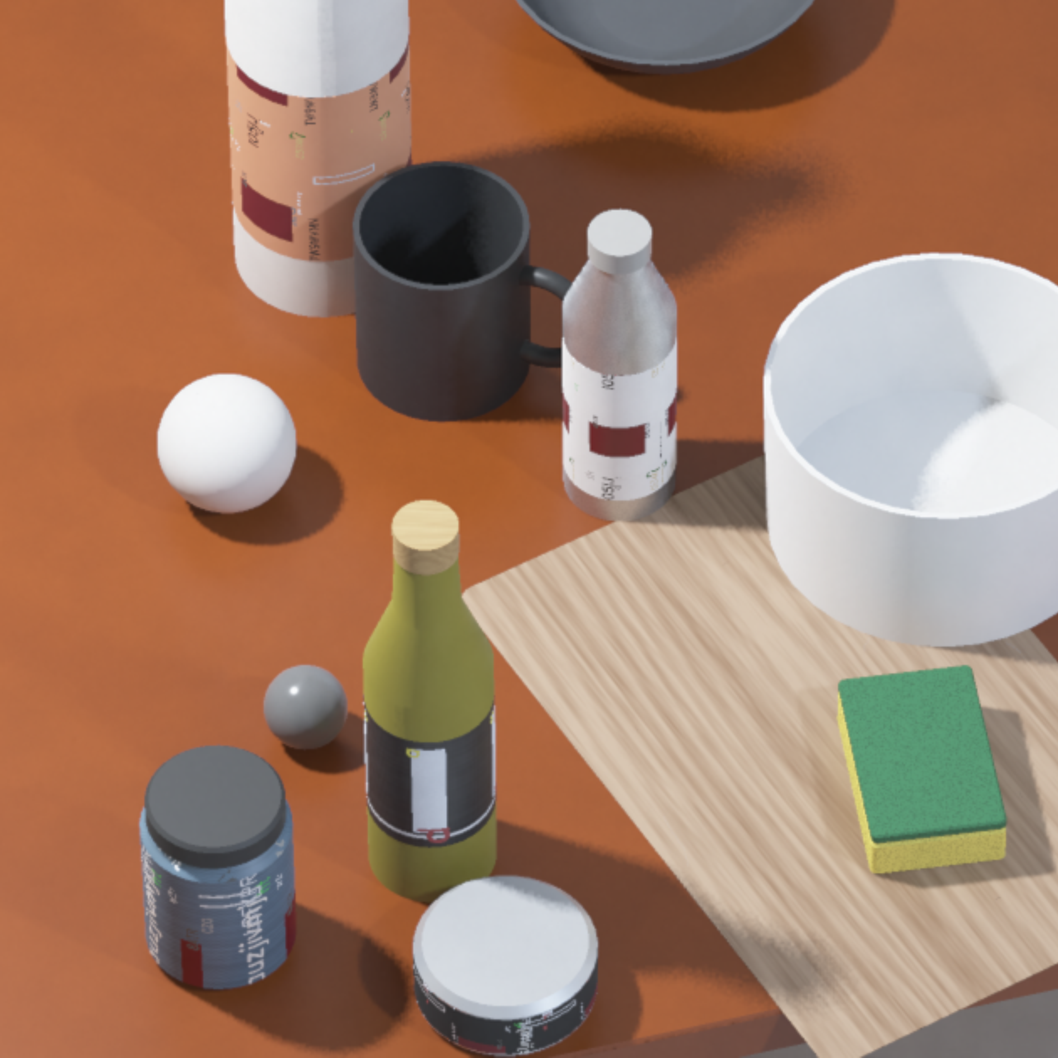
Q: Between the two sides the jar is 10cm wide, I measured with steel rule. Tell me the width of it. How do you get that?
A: Actual span ≈ 10.0 cm (as stated)
There's nothing to calculate: the width is 10.0 cm.
